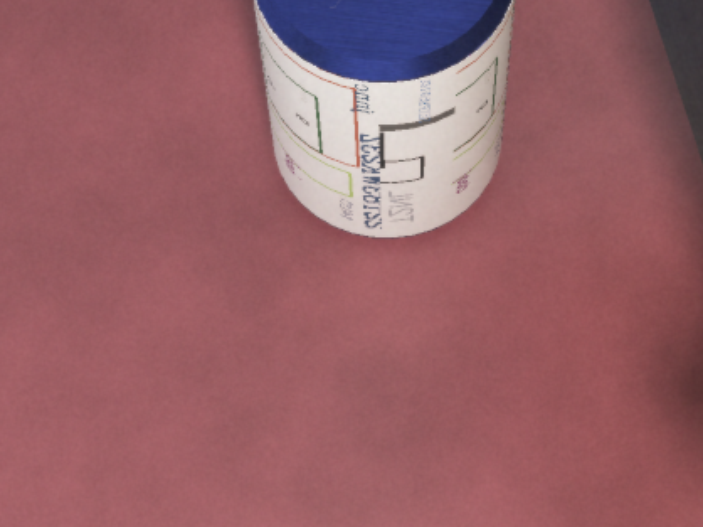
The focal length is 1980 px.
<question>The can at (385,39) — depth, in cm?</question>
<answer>53.5</answer>
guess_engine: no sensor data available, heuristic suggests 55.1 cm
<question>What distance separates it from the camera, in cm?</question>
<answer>53.5</answer>
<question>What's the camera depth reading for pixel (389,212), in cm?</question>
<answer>61</answer>
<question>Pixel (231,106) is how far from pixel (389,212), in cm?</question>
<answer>7.6</answer>
